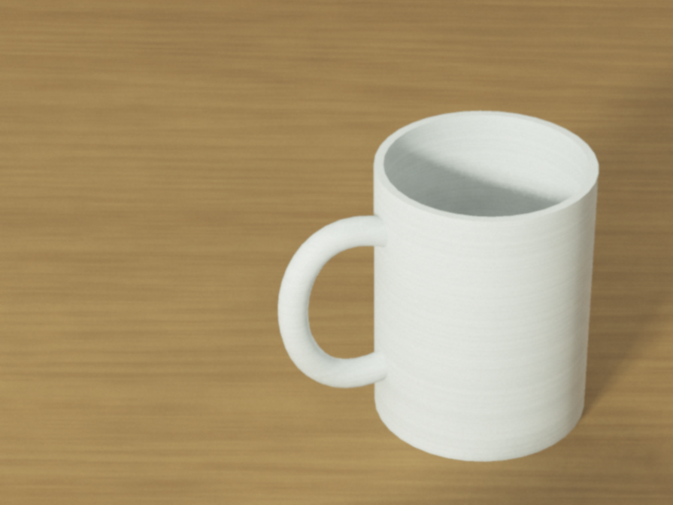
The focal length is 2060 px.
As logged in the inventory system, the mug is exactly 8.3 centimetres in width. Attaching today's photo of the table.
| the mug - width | 8.3 centimetres |
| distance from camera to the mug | 53.7 centimetres |
